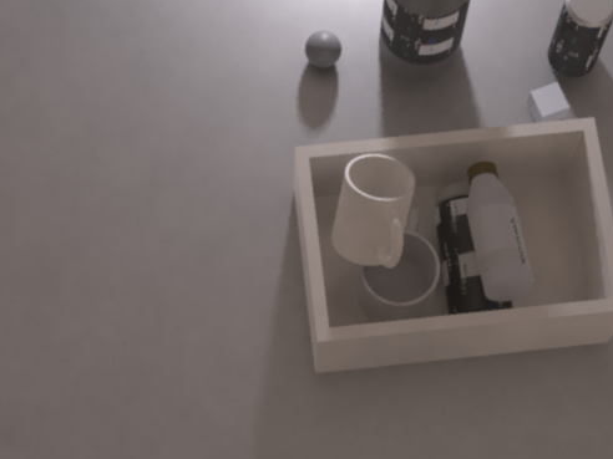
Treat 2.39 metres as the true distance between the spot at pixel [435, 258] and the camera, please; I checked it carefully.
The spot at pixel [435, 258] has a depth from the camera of 2.39 metres.
